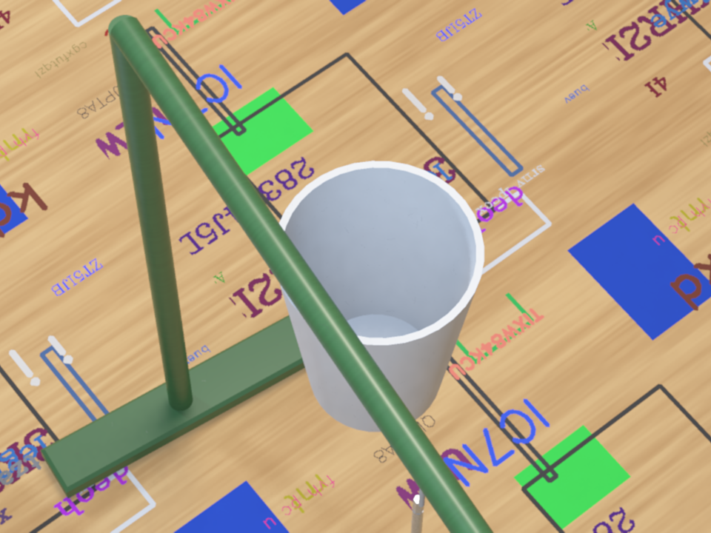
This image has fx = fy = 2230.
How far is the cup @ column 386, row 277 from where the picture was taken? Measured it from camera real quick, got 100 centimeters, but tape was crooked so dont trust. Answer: ~96 centimeters
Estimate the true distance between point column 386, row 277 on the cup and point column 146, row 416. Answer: ~31 centimeters
